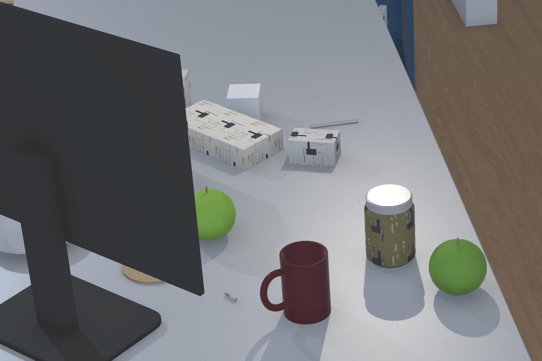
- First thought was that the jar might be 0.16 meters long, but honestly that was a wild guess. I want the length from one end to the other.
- about 0.12 meters
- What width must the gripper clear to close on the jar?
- about 0.07 meters
